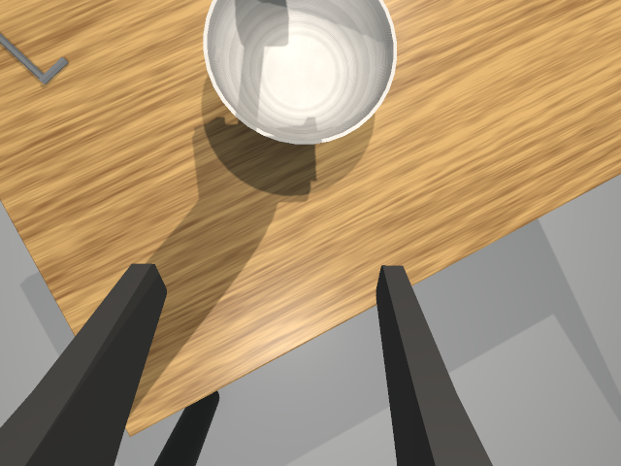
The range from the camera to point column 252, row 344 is 31 centimetres.
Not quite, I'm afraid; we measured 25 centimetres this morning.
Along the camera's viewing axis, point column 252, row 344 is 25 centimetres out.
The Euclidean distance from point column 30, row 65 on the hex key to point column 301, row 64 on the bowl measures 18.8 centimetres.
